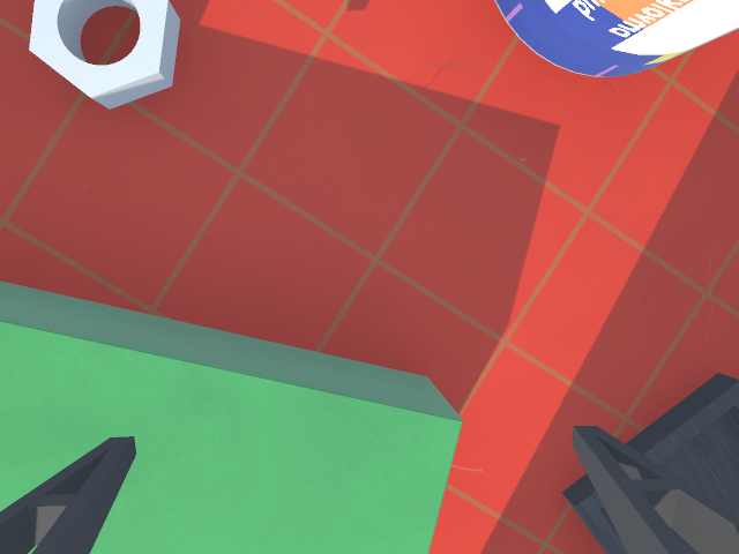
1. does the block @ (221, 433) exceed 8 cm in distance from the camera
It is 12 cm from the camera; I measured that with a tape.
yes
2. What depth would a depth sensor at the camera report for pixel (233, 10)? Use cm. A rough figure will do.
15 cm
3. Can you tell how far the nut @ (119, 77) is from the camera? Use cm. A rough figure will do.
14 cm
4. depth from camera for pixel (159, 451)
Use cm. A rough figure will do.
12 cm
